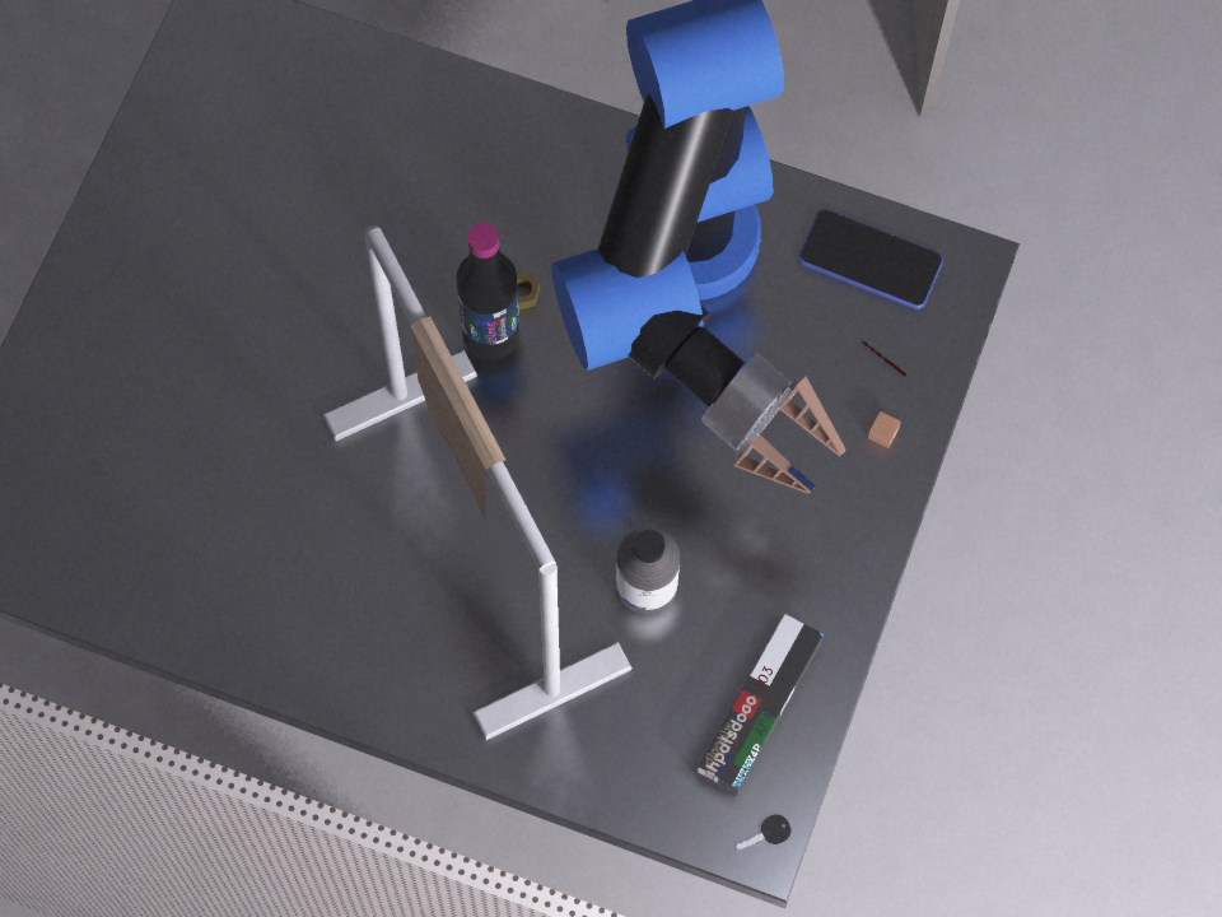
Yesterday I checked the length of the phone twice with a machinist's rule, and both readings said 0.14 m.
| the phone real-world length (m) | 0.14 |
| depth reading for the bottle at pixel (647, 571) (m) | 2.58 |
